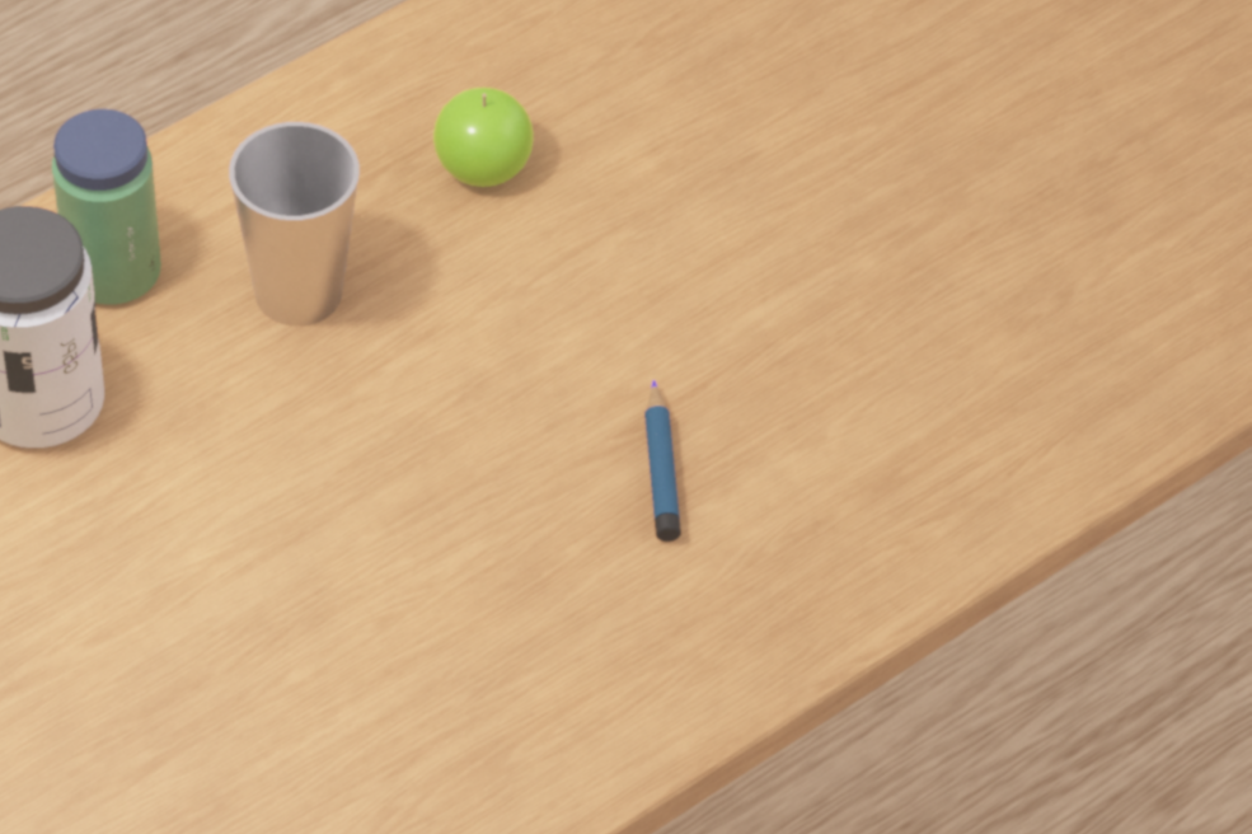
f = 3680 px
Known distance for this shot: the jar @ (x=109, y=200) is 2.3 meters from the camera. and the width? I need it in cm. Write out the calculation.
Distance ≈ 230.0 cm (your figure)
Edge pixels: (58, 210), (155, 202)
Size in pixels = √((155 − 58)² + (210 − 202)²) = 97 px
Actual size = distance × size in pixels / focal length = 230.0 × 97 / 3680 = 6.1 cm
